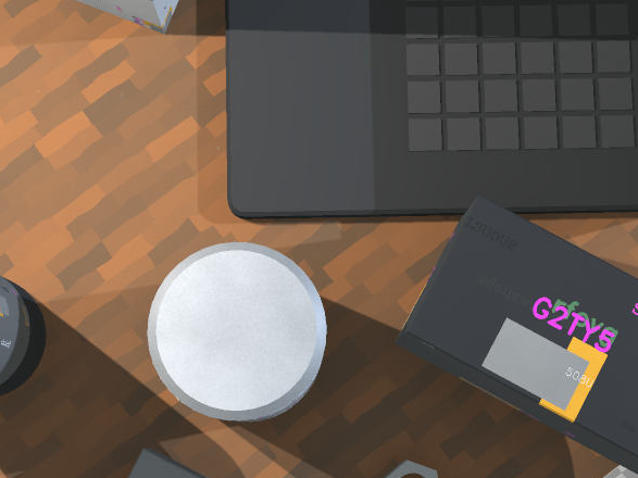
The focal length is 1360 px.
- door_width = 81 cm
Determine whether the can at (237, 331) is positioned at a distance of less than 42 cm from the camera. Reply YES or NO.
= NO
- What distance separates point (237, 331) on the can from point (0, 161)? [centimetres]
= 19
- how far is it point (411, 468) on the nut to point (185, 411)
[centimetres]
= 11
